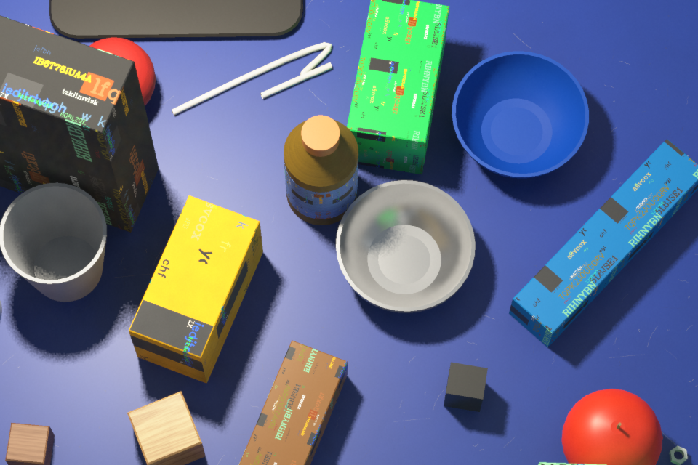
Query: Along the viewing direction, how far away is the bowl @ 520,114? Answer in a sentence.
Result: In camera coordinates, the bowl @ 520,114 has a depth of 169 cm.
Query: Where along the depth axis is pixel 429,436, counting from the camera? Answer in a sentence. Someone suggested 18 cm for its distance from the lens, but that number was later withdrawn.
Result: Pixel 429,436 has a depth from the camera of 160 cm.
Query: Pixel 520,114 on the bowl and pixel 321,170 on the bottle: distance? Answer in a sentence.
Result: The direct distance between pixel 520,114 on the bowl and pixel 321,170 on the bottle works out to 22 cm.
